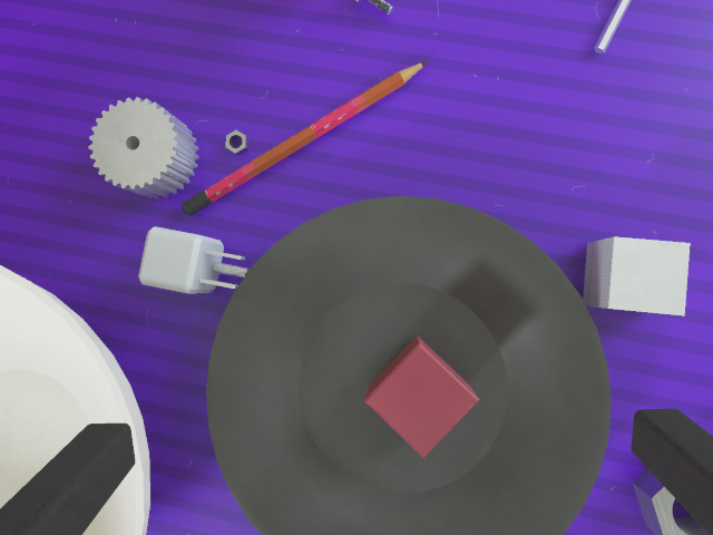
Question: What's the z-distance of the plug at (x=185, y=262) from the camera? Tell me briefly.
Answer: Somewhere near 20.5 cm.

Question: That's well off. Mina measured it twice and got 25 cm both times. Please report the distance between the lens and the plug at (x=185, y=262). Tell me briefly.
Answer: Depth: 25 cm.

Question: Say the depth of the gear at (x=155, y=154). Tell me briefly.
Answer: It's 26.4 cm away.

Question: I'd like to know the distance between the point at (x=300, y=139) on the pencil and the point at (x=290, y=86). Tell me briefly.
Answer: It comes to 3.6 cm.

